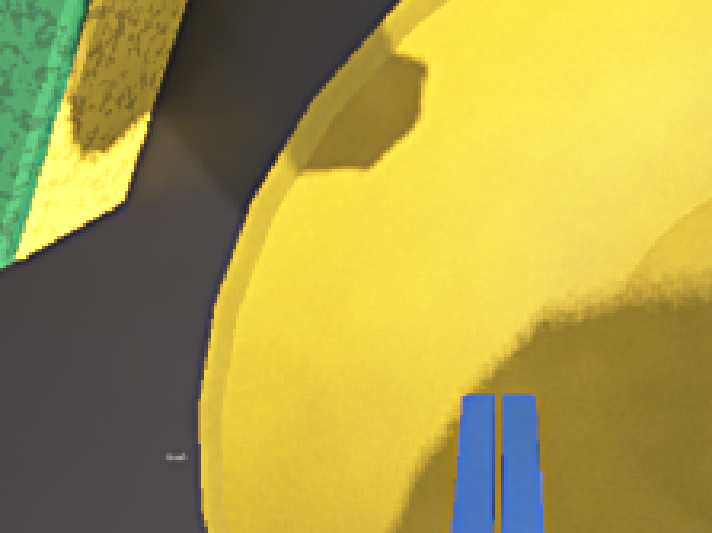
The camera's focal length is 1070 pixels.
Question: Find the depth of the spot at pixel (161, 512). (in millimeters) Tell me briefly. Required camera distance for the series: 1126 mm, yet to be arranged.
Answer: The depth is 218 mm.

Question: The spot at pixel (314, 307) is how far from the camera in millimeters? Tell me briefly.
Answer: The spot at pixel (314, 307) sits about 149 mm away.

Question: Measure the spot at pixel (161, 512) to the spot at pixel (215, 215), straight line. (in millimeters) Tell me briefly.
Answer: Looks like 64 mm.

